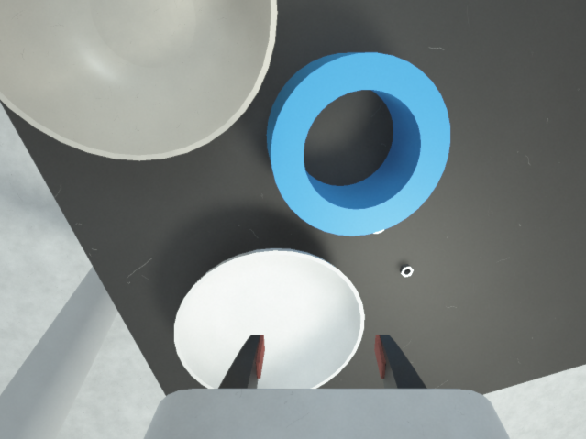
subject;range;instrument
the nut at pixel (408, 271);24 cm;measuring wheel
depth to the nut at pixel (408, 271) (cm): 24
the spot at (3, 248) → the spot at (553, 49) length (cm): 85.7
